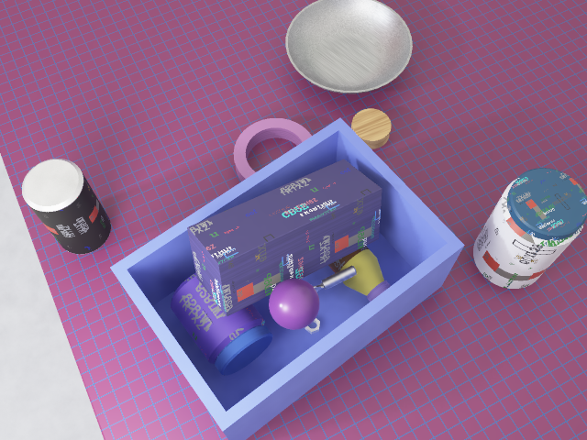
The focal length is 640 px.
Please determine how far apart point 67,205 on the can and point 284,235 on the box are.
24 centimeters
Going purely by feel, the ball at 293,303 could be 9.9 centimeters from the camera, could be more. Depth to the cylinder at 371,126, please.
84.1 centimeters
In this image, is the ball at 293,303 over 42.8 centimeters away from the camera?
yes
